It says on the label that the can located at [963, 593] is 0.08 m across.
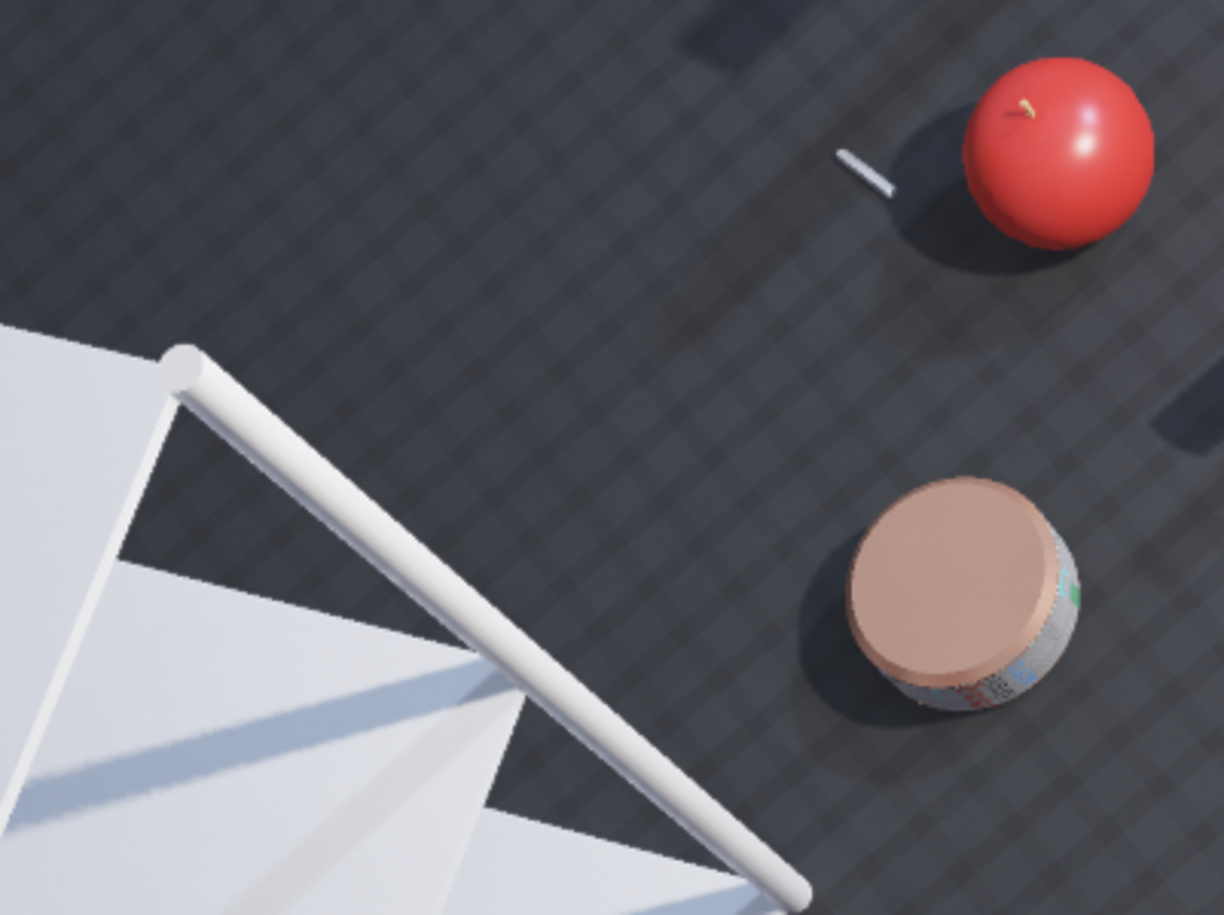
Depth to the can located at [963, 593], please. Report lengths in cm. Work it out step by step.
True size = 8.0 cm (as stated)
Edge pixels: (882, 512), (1041, 671)
Apparent size = √((1041 − 882)² + (671 − 512)²) = 225 px
Focal length ≈ 4740 px
Distance = focal length × true size ÷ apparent size = 4740 × 8.0 ÷ 225 = 168.5 cm
